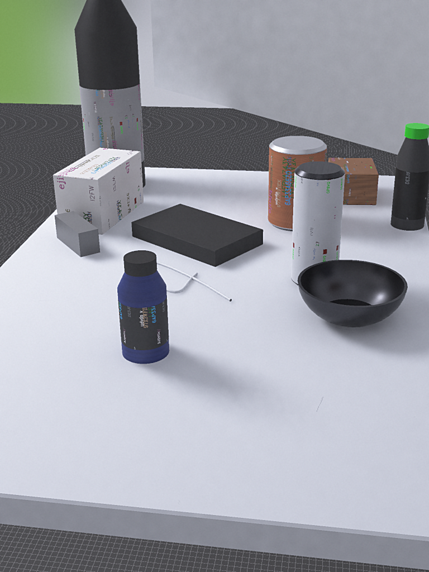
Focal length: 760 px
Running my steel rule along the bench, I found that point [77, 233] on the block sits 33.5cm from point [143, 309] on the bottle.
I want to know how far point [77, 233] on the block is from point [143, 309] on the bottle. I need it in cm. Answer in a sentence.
It comes to 33.5cm.
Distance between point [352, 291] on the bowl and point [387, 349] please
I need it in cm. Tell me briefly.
Straight line: 13.3cm.
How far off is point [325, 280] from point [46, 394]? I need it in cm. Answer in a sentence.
It comes to 40cm.
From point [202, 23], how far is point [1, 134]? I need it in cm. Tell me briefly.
Straight line: 203.4cm.
